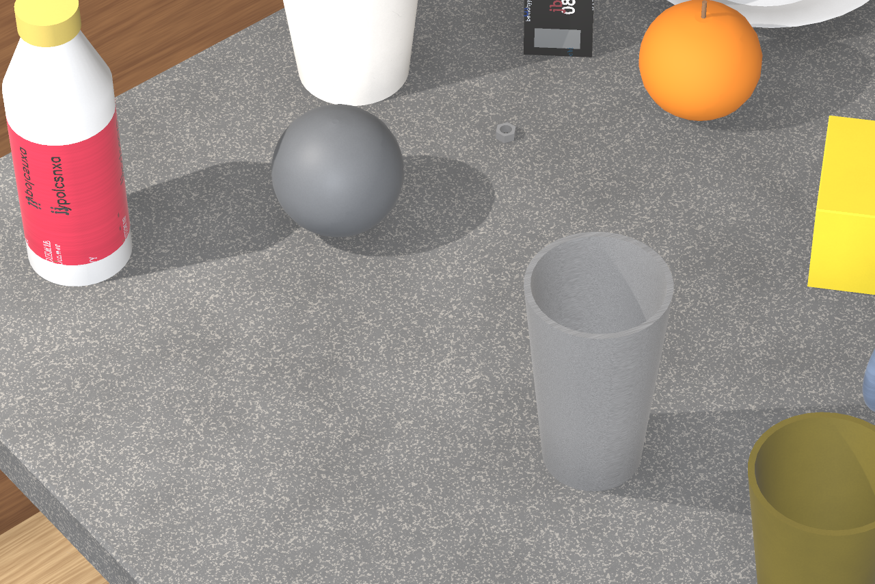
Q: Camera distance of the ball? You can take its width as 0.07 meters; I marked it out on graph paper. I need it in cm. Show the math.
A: Physical span = 7.0 cm (as stated)
Edge pixels: (271, 170), (403, 170)
Span in pixels = 403 − 271 = 132 px
Focal length ≈ 2940 px
Depth = focal length × physical span ÷ span in pixels = 2940 × 7.0 ÷ 132 = 155.9 cm
